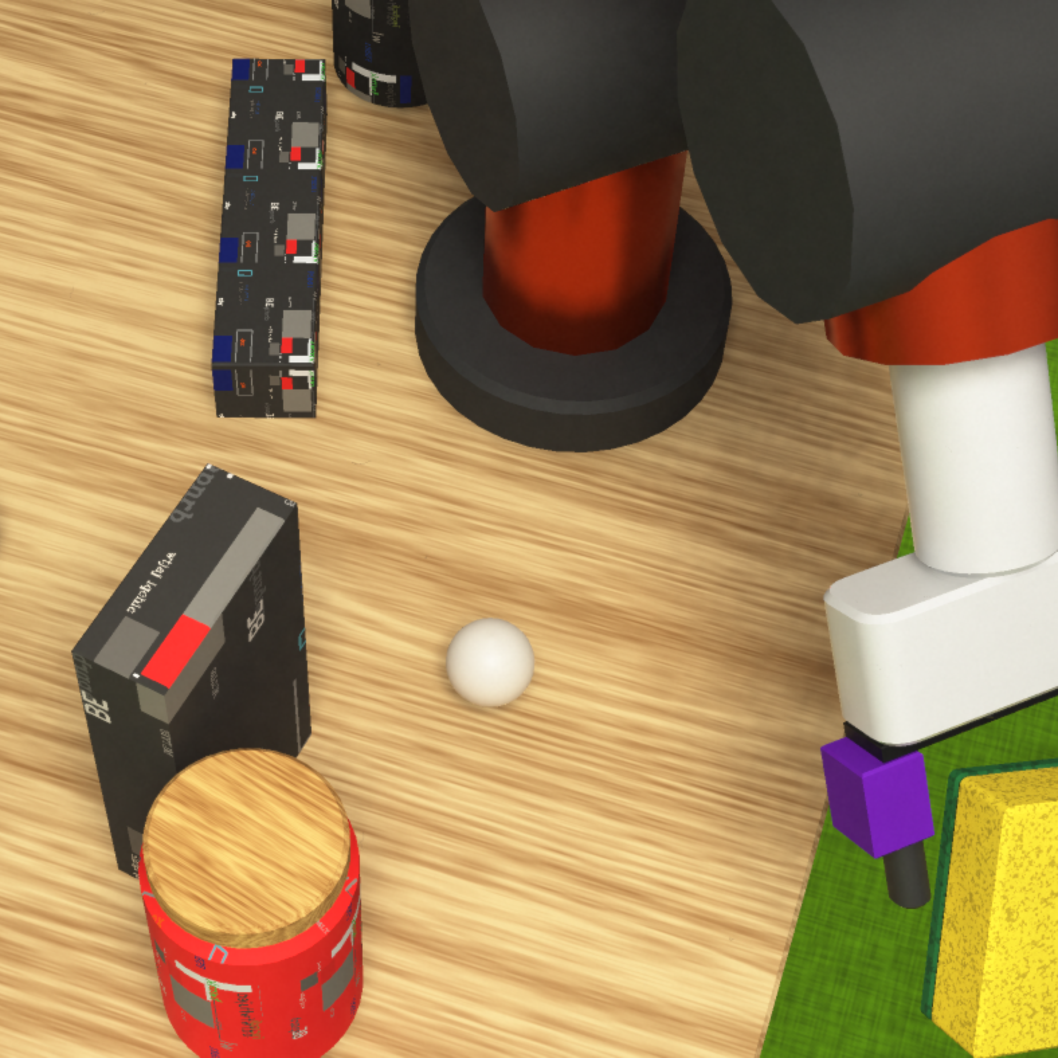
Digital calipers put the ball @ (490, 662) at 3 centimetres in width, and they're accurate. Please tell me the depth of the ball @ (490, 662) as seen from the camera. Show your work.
Real span ~ 3.0 cm (given)
Endpoints: (446, 662), (533, 662)
Span in pixels = 533 - 446 = 87 px
Focal length ~ 2380 px
Depth = focal length * real span / span in pixels = 2380 * 3.0 / 87 = 82.1 cm
